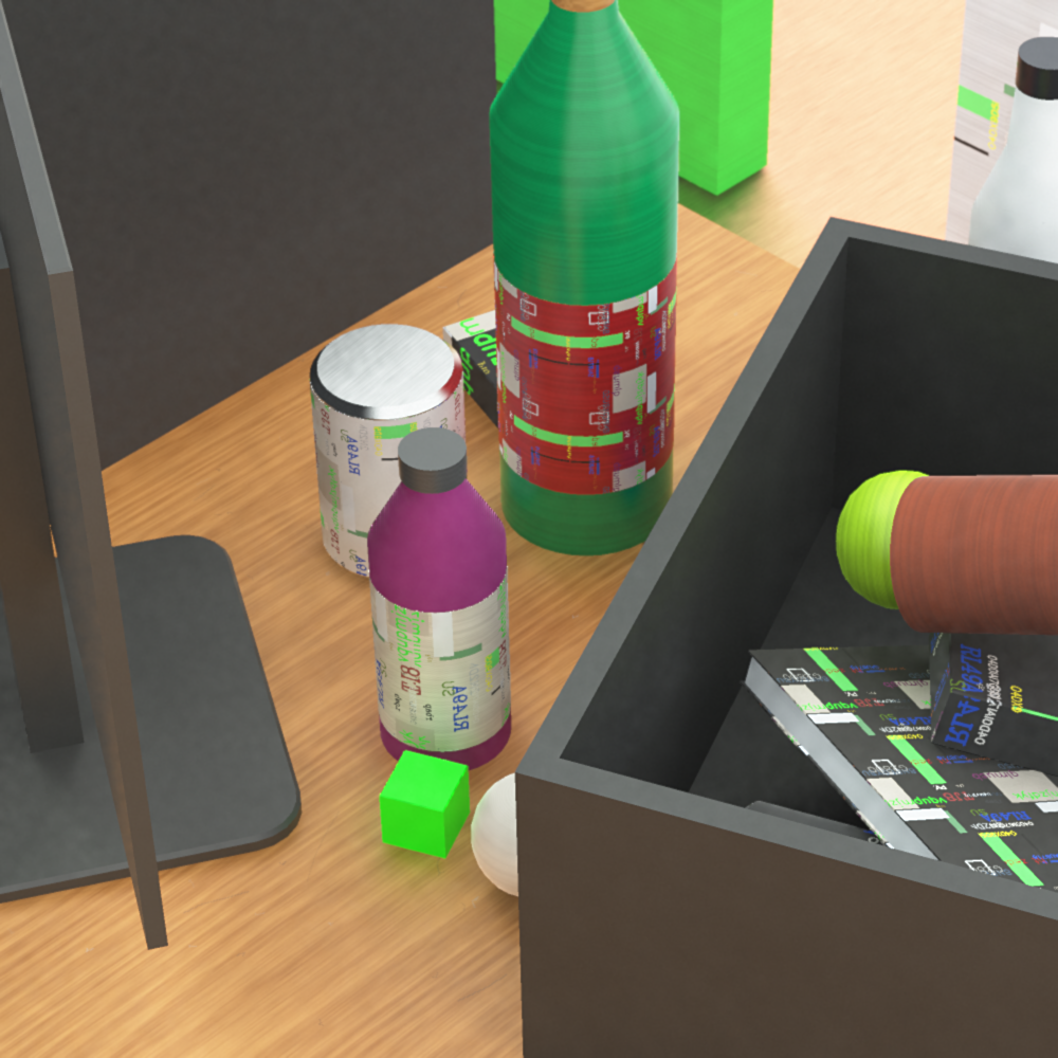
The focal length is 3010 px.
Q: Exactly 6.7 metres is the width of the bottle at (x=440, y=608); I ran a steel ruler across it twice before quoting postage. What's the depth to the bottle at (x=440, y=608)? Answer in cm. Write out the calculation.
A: 6.7 metres can't be right, so I'll go by the picture.
Physical size ~ 6.1 cm
Endpoints: (371, 601), (507, 596)
Size in the image = sqrt((507 - 371)**2 + (601 - 596)**2) = 136 px
Depth = focal length * physical size / size in the image = 3010 * 6.1 / 136 = 135.0 cm
